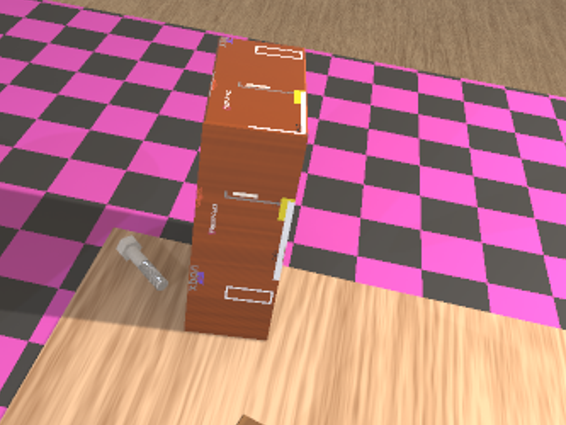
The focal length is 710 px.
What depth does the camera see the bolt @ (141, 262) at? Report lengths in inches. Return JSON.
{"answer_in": 12}
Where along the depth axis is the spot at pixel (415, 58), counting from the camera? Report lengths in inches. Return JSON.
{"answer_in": 102.4}
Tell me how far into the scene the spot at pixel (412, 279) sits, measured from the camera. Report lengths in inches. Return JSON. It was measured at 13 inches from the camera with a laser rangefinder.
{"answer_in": 13}
